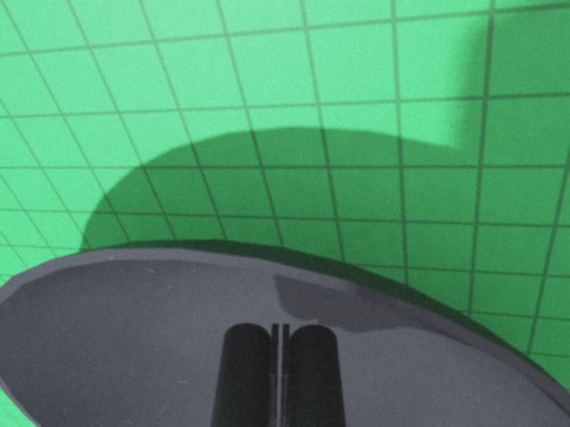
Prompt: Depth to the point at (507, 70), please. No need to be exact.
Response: Approx. 0.09 m.

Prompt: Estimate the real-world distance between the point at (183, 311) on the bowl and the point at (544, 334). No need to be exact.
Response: Approx. 0.1 m.

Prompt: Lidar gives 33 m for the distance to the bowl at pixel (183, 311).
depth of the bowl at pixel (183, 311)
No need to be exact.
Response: 33 m can't be right. It looks like about 0.16 m.

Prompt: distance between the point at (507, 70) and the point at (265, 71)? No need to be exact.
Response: Approx. 0.04 m.

